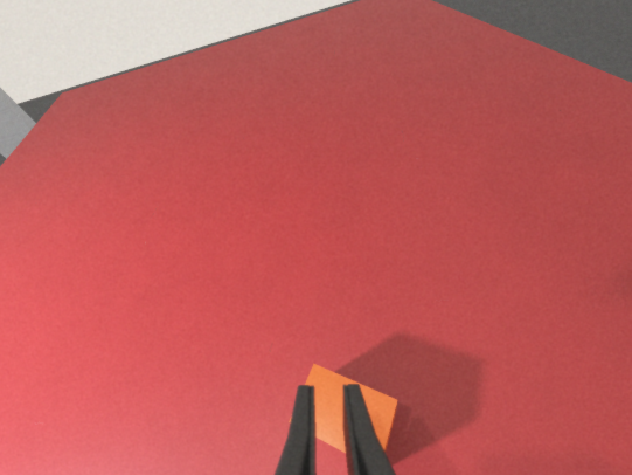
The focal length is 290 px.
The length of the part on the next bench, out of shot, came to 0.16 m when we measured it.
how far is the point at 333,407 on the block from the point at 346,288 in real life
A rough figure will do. 0.1 m
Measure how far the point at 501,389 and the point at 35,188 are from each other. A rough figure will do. 0.64 m
